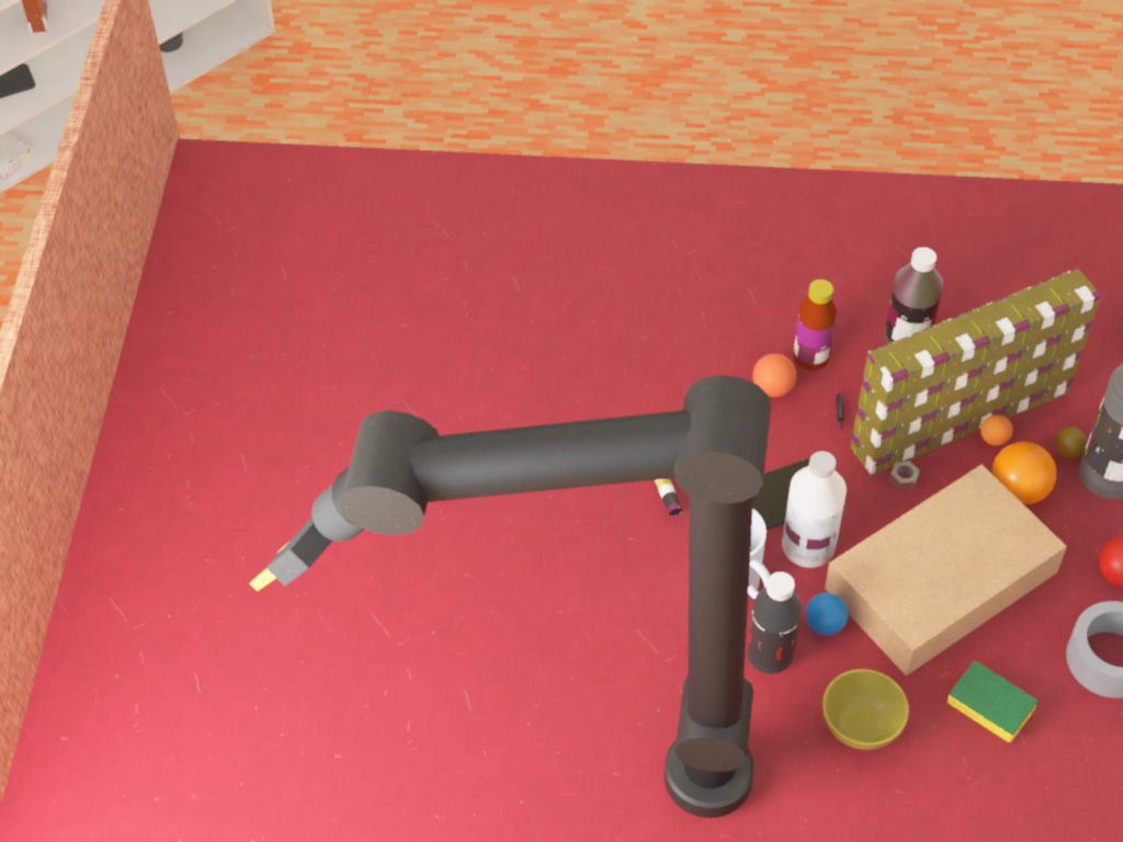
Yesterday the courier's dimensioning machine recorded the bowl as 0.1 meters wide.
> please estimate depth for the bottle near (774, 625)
2.35 meters
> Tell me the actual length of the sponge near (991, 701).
0.09 meters
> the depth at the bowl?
2.41 meters
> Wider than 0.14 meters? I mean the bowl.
No
